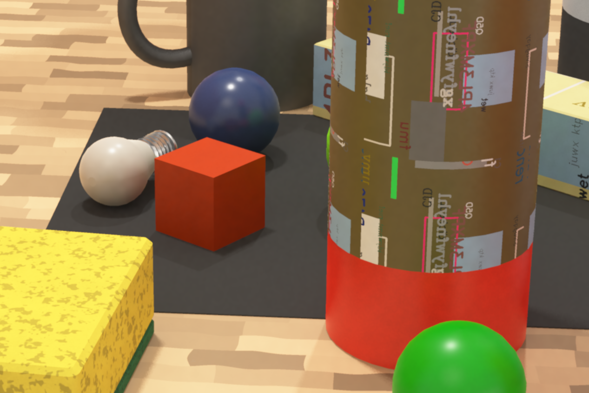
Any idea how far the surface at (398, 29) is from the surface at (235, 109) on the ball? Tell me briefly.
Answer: Just about 21.9 centimetres.
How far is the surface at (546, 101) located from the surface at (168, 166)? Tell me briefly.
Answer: Roughly 17.9 centimetres in a straight line.
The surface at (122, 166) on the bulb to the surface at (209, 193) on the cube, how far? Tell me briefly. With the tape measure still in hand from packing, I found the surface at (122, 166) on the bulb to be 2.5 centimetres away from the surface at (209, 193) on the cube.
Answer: 2.5 centimetres
